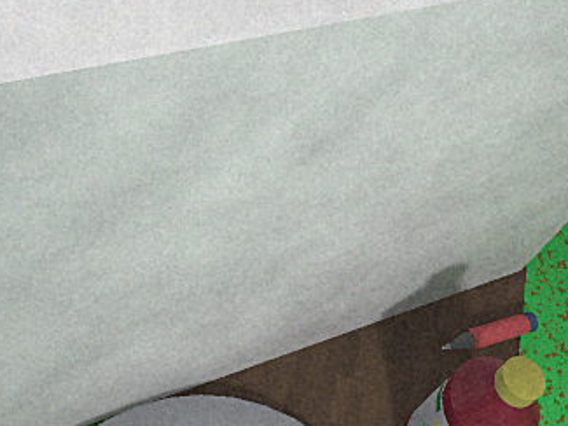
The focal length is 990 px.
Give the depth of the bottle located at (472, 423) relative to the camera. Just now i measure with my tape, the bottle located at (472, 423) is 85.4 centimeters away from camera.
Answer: 85.4 centimeters
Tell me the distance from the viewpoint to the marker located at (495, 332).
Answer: 104.7 centimeters
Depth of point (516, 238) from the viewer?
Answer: 100.5 centimeters
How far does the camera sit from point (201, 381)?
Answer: 94.6 centimeters
